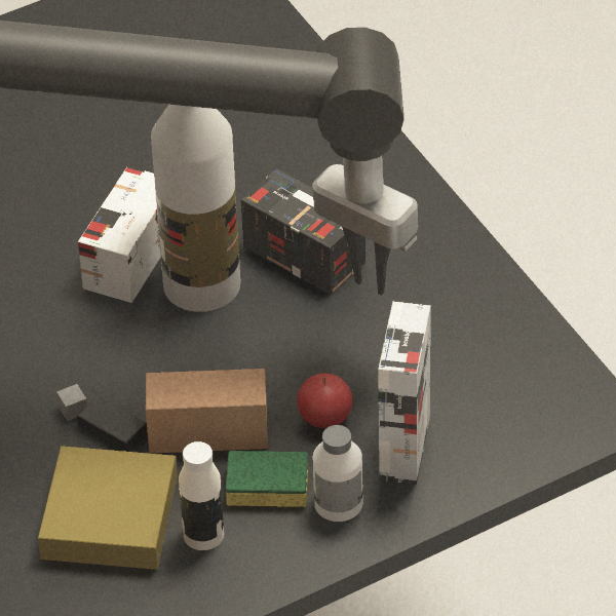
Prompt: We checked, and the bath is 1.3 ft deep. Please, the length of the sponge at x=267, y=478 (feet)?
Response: about 0.3 ft

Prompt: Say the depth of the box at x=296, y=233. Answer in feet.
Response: about 11.5 ft

